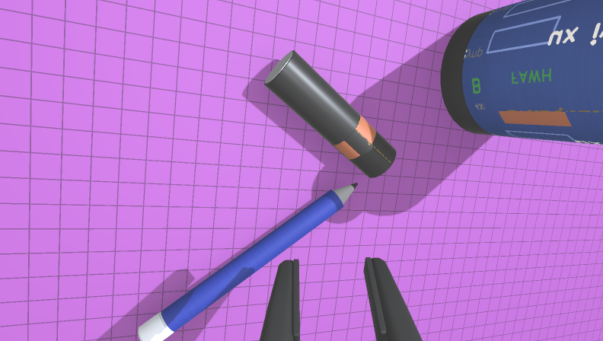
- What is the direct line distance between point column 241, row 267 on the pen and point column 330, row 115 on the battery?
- 7.4 cm.
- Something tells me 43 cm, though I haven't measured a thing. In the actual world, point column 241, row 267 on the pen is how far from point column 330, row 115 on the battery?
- 7.4 cm.
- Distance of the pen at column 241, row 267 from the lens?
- 15.3 cm.
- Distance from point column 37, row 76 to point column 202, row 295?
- 10 cm.
